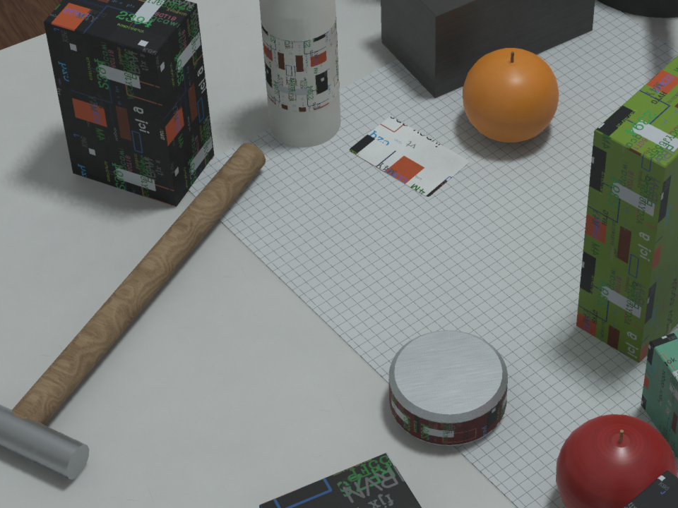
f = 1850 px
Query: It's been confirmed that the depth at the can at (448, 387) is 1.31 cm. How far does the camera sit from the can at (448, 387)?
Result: About 1.31 metres, going by the photo. Is 1.31 cm a typo?
